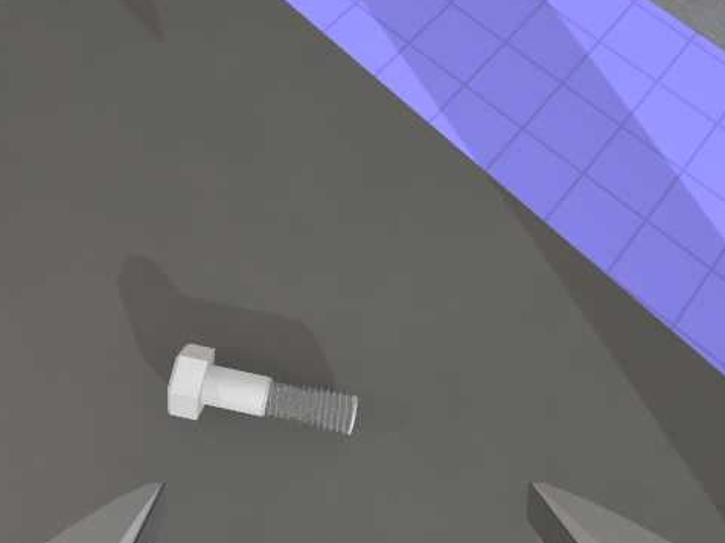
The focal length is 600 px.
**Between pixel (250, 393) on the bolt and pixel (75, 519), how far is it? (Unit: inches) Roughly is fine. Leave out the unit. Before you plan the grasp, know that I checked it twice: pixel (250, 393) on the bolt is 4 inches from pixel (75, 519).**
4

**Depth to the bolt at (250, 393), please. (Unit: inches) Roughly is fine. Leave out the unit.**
11

